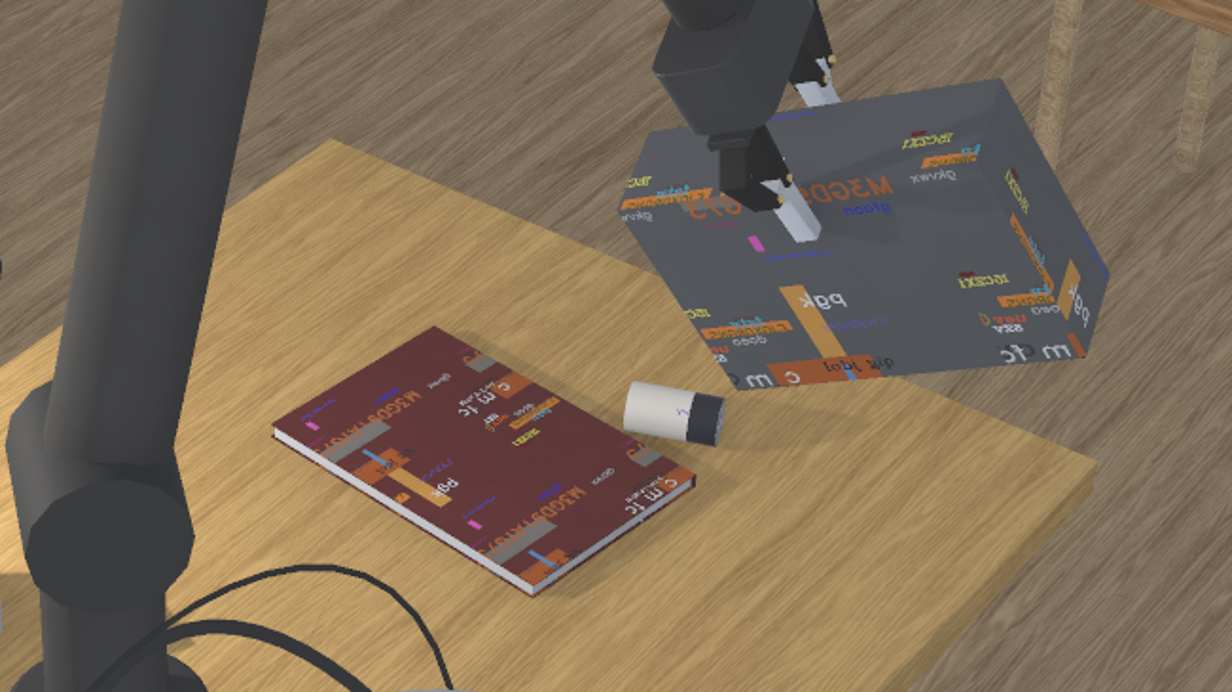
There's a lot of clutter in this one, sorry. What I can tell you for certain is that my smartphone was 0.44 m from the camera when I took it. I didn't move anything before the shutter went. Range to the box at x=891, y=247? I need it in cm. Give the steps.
Real size ≈ 22.7 cm
Edge pixels: (661, 276), (1075, 212)
Size in the image = √((1075 - 661)² + (276 - 212)²) = 419 px
Focal length ≈ 3300 px
Distance = focal length · real size / size in the image = 3300 · 22.7 / 419 = 178.8 cm
